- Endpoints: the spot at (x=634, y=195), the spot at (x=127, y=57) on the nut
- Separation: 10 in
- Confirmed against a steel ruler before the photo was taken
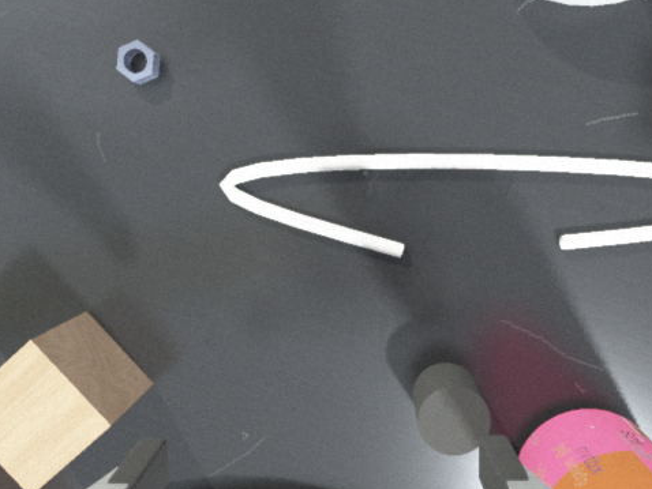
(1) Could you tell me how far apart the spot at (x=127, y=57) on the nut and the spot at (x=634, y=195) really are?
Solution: 10 in.
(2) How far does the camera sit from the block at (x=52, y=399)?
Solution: Around 10.4 in.
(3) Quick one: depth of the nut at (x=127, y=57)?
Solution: Around 11.3 in.
